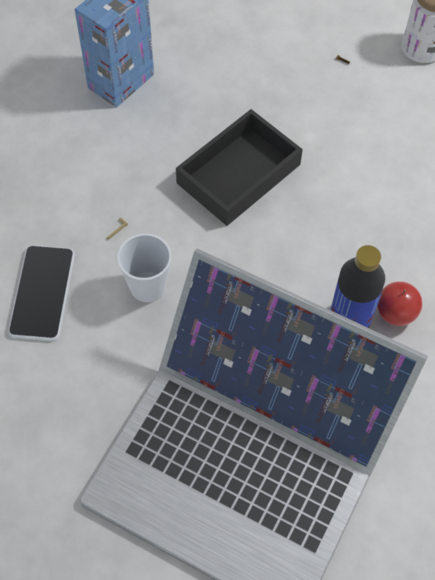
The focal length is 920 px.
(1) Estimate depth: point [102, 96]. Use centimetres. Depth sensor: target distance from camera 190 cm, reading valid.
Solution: 190 cm.
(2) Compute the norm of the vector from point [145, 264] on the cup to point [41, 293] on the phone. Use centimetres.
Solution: 19.7 cm.
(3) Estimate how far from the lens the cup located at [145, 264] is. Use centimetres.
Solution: 168.5 cm.
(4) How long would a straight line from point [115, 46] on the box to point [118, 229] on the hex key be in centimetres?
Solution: 35 cm.
